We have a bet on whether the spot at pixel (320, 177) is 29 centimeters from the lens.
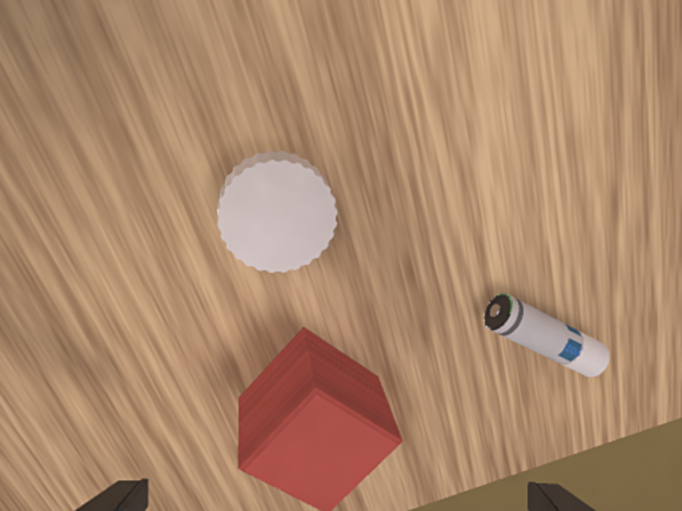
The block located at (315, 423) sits 17 centimeters from the camera.
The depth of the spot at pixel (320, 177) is 16 centimeters.
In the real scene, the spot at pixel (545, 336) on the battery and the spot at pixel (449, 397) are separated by 5 centimeters, point to point.
